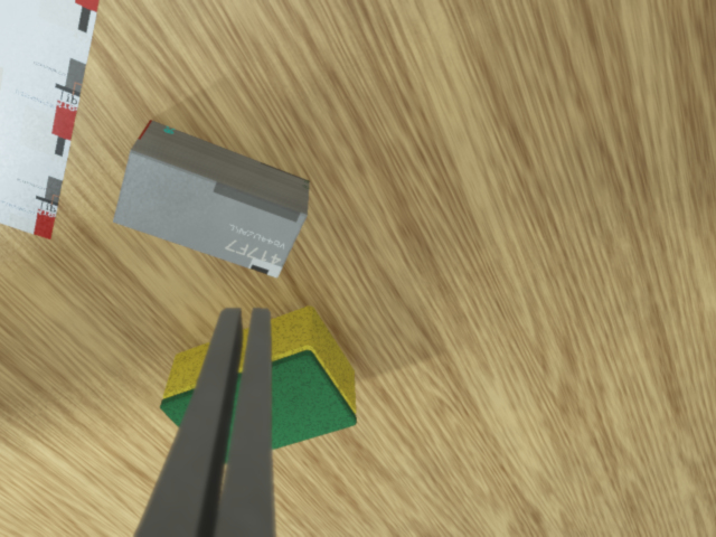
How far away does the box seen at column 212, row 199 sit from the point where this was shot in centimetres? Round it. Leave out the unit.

23

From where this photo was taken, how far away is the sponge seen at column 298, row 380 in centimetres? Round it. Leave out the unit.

29

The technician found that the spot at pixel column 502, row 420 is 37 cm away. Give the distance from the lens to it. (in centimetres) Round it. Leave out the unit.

37

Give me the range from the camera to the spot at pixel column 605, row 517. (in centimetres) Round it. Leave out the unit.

44

